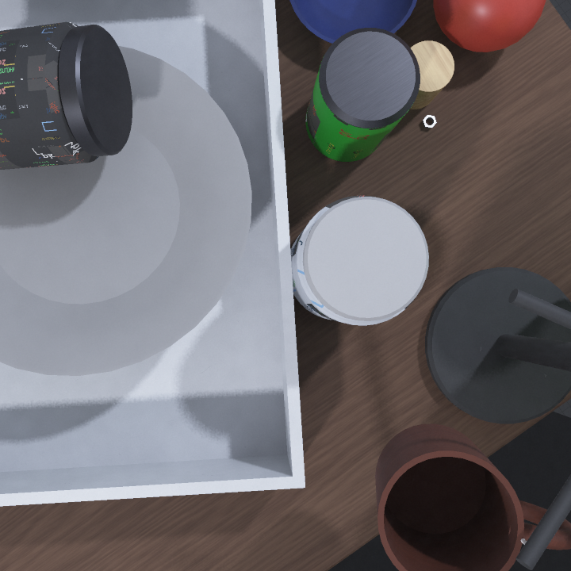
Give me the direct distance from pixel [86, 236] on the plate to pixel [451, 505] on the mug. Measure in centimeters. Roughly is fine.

31 cm.

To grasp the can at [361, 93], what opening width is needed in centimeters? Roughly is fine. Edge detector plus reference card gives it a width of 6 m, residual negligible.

About 6 cm, going by the photo. Is 6 m a typo?

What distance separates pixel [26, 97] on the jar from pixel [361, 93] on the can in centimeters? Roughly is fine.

21 cm.

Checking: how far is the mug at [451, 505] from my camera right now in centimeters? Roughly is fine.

45 cm.

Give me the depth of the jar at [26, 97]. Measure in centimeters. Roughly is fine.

44 cm.

